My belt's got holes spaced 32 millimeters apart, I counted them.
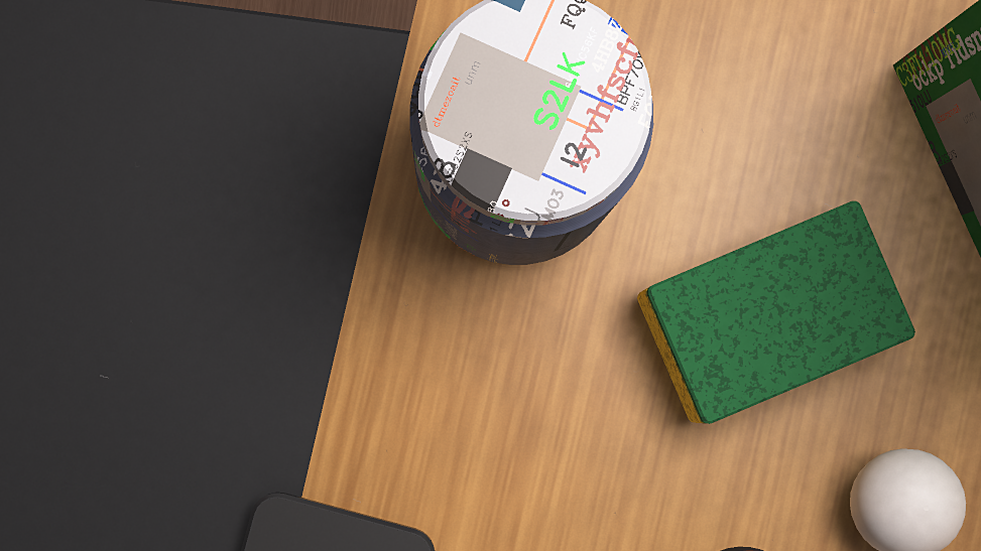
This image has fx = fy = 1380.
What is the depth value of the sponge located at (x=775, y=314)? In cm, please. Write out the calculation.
Physical size ≈ 9.2 cm
Opposite edges: (664, 361), (887, 267)
Size in pixels = √((887 - 664)² + (361 - 267)²) = 242 px
Distance from the camera = focal length × physical size / size in pixels = 1380 × 9.2 / 242 = 52.5 cm
